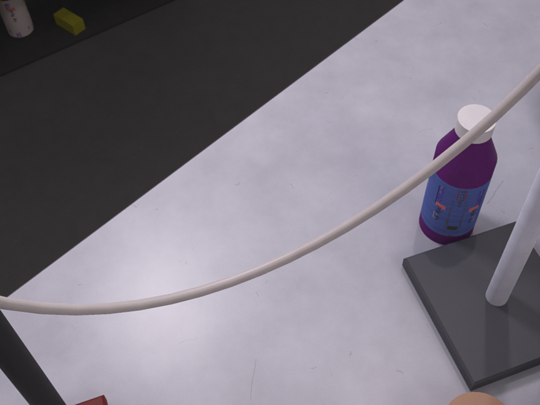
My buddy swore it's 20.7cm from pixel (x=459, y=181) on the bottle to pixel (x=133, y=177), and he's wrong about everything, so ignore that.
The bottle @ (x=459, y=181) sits 58.9cm from the camera.
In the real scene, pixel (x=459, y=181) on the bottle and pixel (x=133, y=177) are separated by 129.4cm, point to point.
